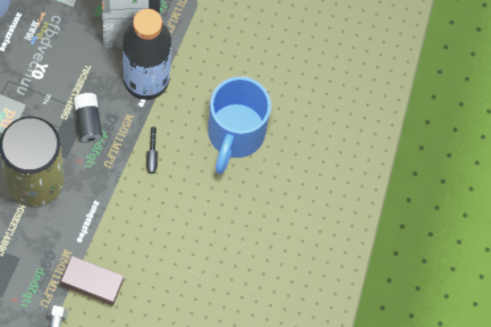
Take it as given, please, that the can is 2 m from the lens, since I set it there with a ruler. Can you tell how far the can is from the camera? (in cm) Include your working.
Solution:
Distance ≈ 200.0 cm, as given
Answer: 200.0 cm
